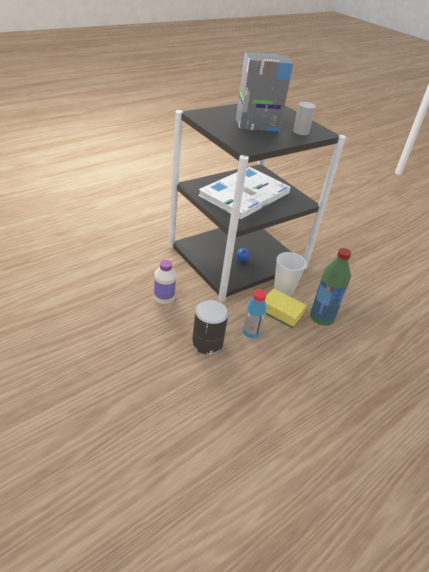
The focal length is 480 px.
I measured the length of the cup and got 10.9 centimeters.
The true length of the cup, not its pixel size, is 10.9 centimeters.
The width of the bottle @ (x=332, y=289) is 6.3 centimeters.
